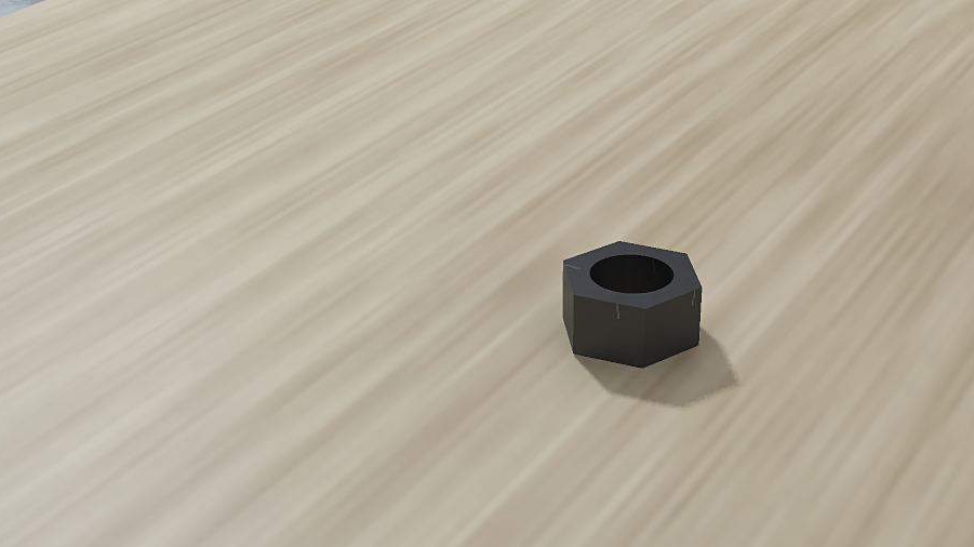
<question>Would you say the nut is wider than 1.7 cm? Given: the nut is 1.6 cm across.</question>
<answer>Nope.</answer>
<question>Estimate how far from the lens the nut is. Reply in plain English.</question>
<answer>The depth is 18.8 cm.</answer>
